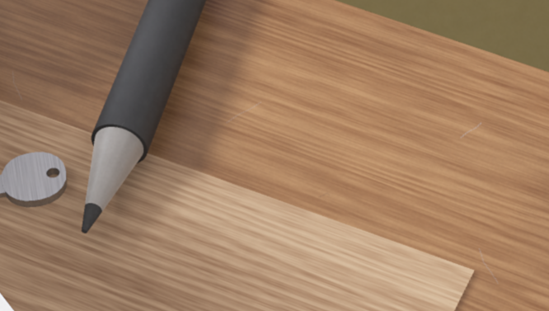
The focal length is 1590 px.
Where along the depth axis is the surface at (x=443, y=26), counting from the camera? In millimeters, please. 1435 mm
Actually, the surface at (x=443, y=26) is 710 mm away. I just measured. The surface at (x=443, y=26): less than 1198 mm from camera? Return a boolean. true
